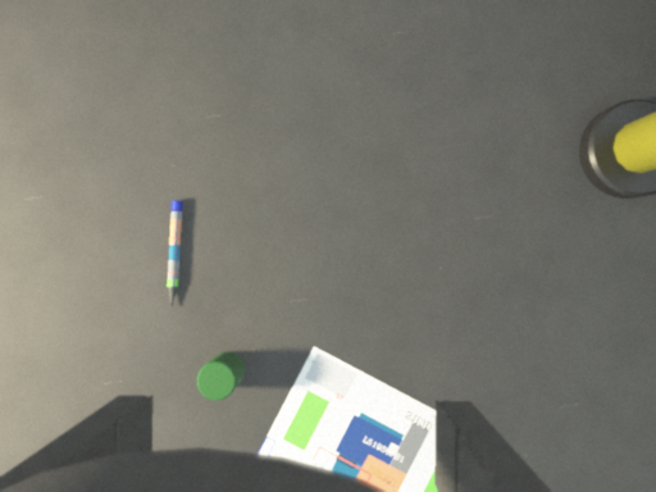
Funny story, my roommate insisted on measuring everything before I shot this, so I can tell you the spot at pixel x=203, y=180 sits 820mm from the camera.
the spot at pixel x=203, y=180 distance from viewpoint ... 820mm
